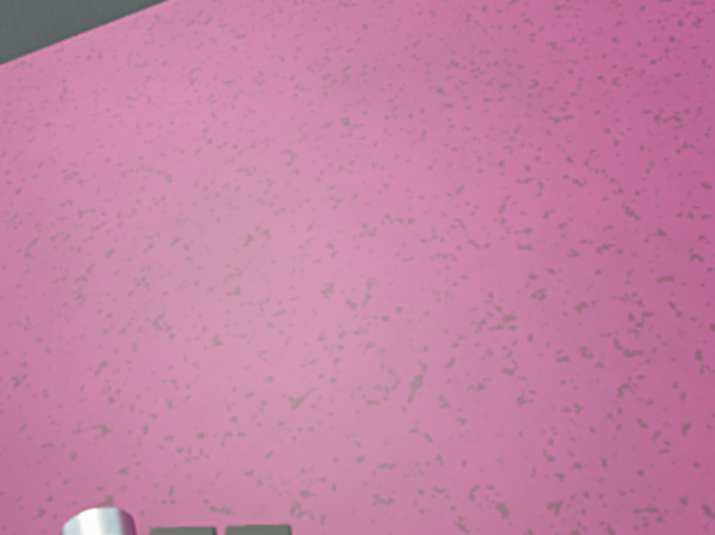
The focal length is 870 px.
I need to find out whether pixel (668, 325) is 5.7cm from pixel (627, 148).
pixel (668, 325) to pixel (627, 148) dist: 4.5cm
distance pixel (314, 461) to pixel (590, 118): 9.4cm
